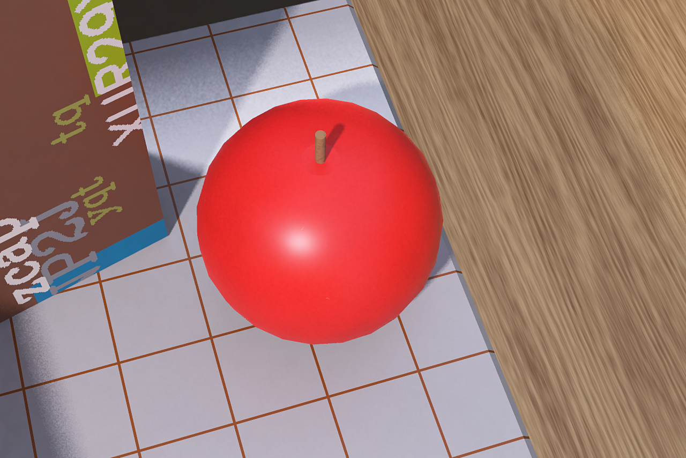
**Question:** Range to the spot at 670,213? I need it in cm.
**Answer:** 134

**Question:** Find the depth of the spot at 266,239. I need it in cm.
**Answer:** 25.5

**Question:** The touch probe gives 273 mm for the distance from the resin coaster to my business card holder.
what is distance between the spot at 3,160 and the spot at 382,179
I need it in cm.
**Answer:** 8.6

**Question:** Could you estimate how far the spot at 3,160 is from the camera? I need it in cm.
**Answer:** 24.6

